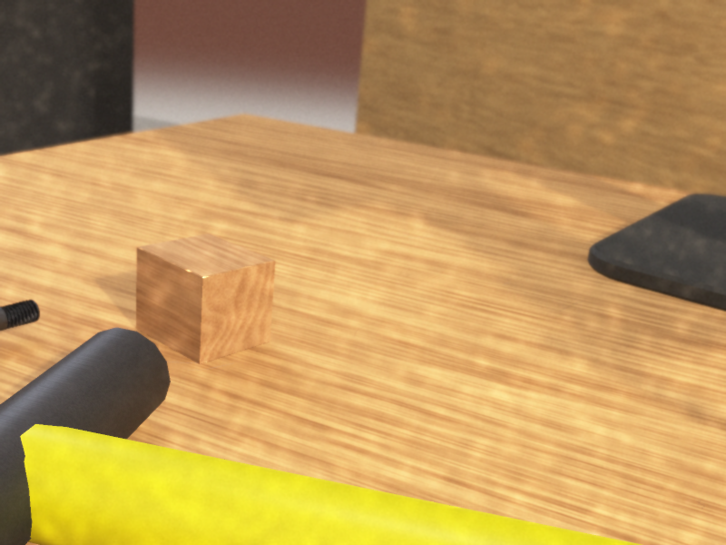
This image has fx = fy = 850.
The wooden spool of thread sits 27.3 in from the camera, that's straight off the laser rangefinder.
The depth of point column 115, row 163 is 21 in.
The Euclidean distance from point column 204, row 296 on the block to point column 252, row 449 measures 2.3 in.
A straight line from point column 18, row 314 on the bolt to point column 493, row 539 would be 7.2 in long.
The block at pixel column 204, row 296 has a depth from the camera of 10.6 in.
